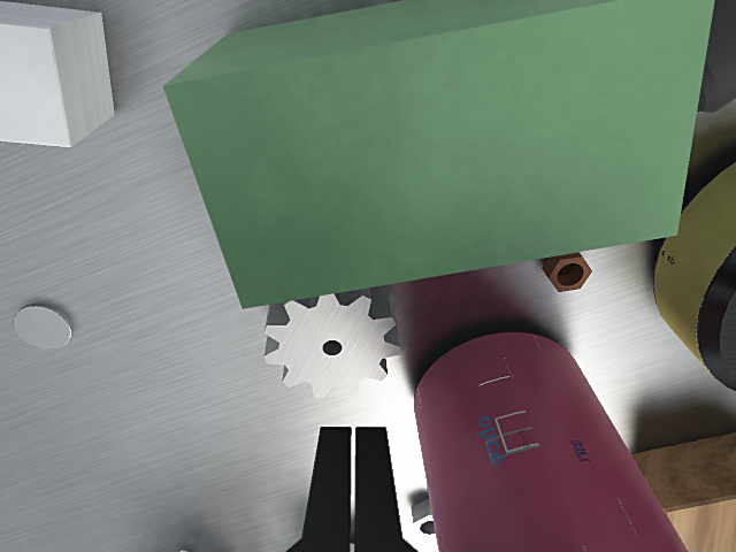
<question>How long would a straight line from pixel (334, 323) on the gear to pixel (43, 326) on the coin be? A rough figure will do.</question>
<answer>I get 10 centimetres.</answer>
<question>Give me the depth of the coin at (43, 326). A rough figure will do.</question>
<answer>18 centimetres from the camera.</answer>
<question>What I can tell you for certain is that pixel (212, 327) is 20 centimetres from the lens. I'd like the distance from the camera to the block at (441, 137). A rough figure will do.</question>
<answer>It's 10 centimetres away.</answer>
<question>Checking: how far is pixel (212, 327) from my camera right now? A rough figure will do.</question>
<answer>I'll go with the given 20 centimetres.</answer>
